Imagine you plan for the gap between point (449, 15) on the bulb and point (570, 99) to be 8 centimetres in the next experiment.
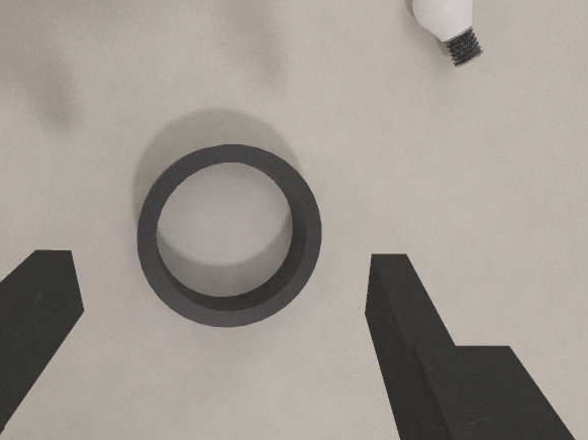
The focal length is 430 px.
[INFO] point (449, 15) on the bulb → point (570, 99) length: 12.8 centimetres.
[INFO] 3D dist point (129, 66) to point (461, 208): 21.5 centimetres.
